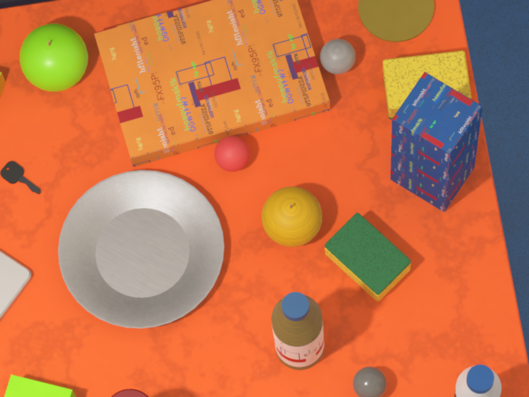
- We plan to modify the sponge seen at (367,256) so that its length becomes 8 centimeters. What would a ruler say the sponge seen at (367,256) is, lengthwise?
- 9 centimeters.
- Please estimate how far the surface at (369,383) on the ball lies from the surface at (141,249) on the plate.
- 32 centimeters.
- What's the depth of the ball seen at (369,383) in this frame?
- 256 centimeters.
